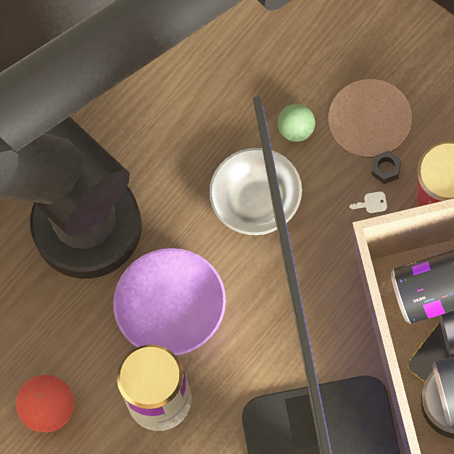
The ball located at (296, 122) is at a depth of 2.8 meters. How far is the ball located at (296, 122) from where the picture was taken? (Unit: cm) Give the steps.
Distance from the camera = 280.0 cm, as given
Answer: 280.0 cm
